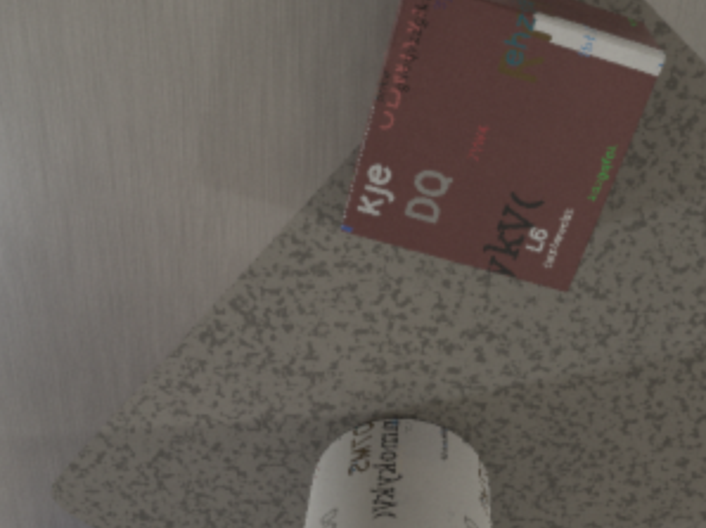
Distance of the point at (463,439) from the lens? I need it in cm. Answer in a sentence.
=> The camera sees the point at (463,439) at a depth of 35.4 cm.
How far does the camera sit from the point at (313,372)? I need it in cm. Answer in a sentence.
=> The point at (313,372) has a depth from the camera of 35.1 cm.
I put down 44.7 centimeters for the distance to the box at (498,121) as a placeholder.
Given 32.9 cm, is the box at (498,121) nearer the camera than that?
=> yes
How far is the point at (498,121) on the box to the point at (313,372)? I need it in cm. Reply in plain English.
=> Straight-line distance, the point at (498,121) on the box to the point at (313,372): 12.7 cm.
